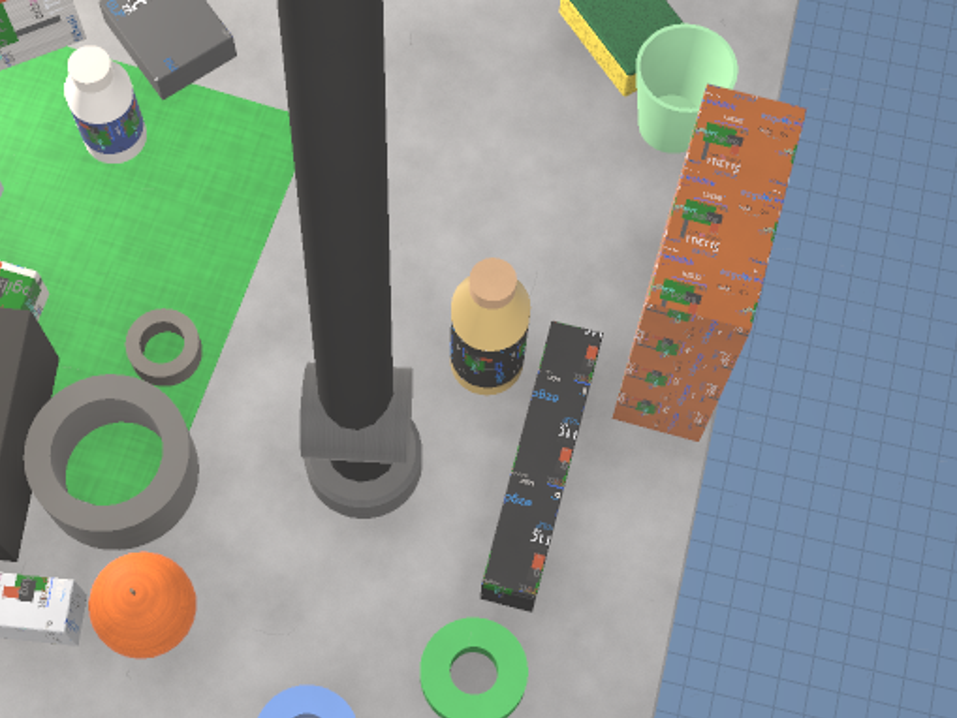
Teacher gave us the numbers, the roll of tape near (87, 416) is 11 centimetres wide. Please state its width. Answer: 11 centimetres
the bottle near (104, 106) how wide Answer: 4.6 centimetres
